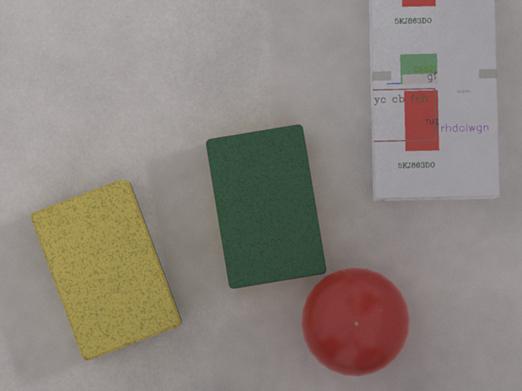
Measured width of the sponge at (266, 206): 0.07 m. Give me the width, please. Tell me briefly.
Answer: No need to estimate: it's 0.07 m.
